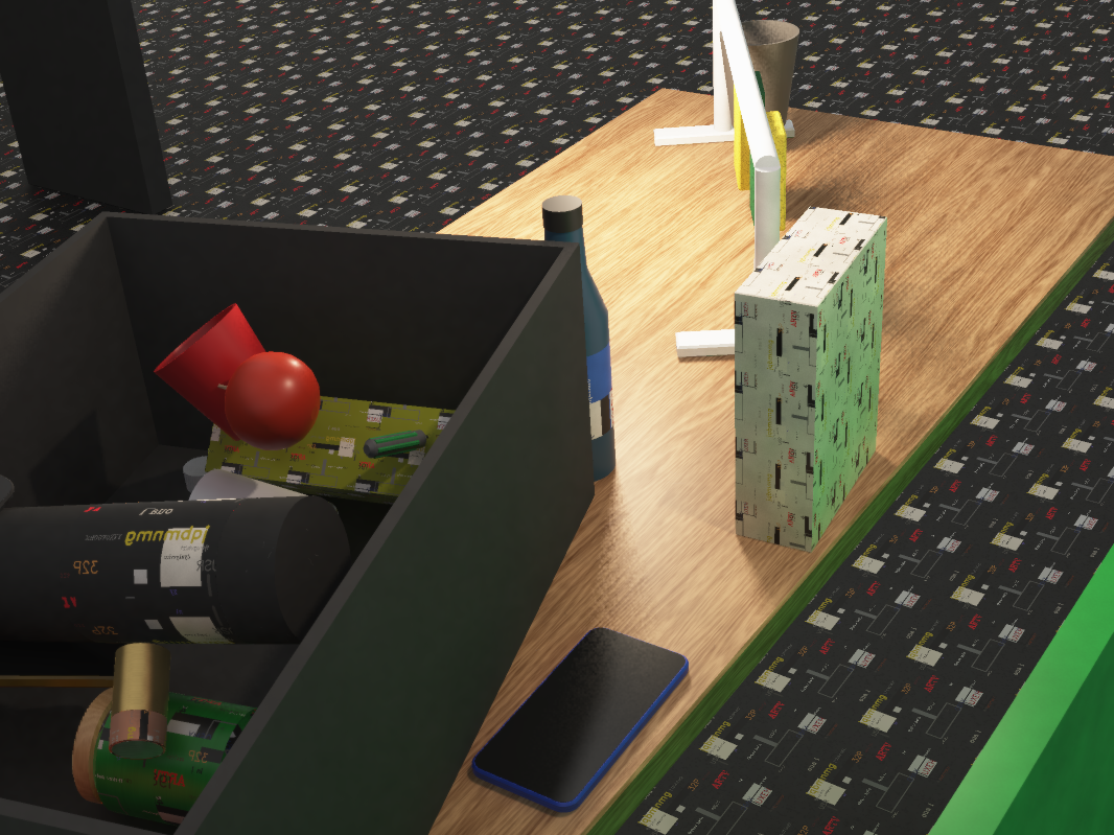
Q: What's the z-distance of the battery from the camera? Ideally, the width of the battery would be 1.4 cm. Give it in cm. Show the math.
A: True size: about 3.2 cm
Edges: (112, 699), (167, 702)
Size in the image = sqrt((167 - 112)^2 + (702 - 699)^2) = 55 px
Focal length: about 1580 px
Depth = focal length * true size / size in the image = 1580 * 3.2 / 55 = 91.9 cm
